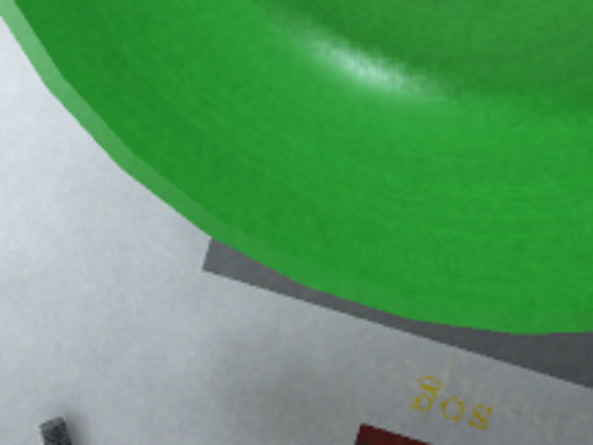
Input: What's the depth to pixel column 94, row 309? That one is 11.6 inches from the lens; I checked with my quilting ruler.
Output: The answer is 11.6 inches.
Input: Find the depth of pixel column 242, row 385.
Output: 11.8 inches.
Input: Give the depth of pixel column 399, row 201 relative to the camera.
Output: Depth: 9.7 inches.
